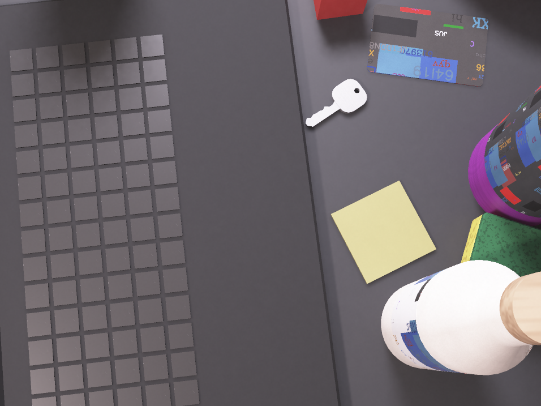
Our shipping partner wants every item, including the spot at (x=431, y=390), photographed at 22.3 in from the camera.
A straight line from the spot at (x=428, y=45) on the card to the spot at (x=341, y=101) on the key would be 3.1 in long.
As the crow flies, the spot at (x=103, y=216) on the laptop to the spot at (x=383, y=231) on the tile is 7.8 in.
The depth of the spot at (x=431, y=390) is 21.4 in.
